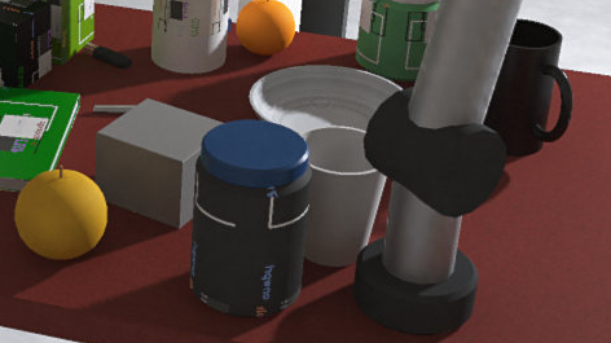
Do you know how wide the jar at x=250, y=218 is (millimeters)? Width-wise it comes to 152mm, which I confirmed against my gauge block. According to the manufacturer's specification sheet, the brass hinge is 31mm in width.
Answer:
152
